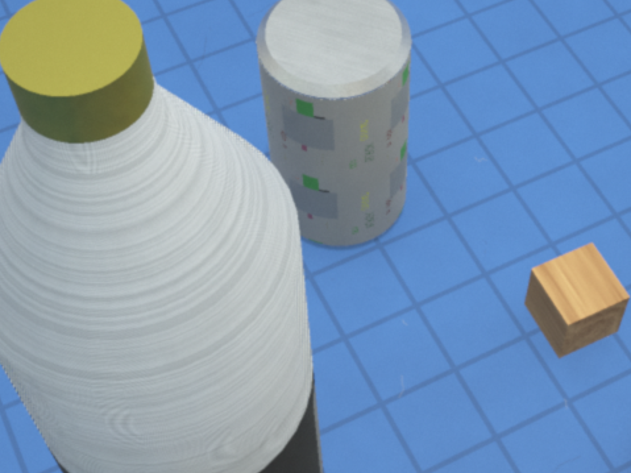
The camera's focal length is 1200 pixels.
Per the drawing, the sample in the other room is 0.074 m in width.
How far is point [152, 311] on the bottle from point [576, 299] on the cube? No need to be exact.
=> 0.29 m.
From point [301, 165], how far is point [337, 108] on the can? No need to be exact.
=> 0.05 m.
